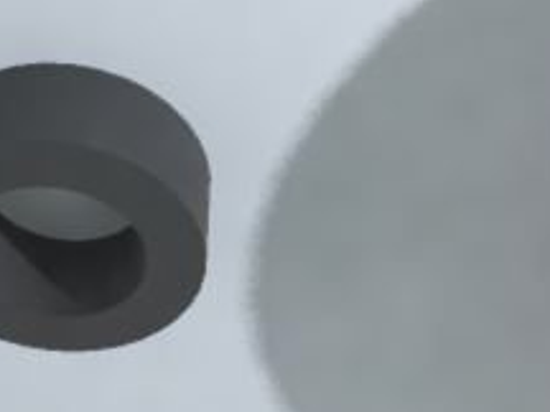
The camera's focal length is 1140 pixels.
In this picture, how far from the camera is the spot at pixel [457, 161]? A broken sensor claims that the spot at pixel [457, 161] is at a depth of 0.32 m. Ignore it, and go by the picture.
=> Approx. 0.201 m.
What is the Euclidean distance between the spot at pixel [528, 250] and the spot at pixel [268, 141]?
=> Approx. 0.055 m.
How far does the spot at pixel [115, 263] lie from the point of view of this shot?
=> Approx. 0.206 m.
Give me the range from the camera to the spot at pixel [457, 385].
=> Approx. 0.245 m.
